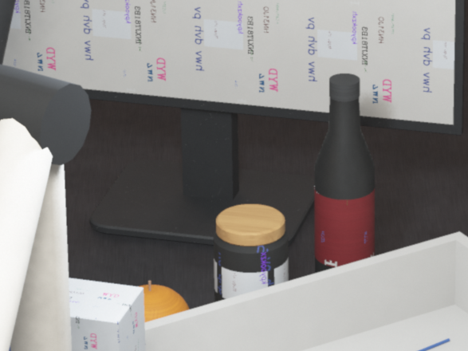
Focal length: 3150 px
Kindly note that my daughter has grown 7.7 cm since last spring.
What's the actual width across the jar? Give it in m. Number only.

0.07

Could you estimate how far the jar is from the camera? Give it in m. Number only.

3.04

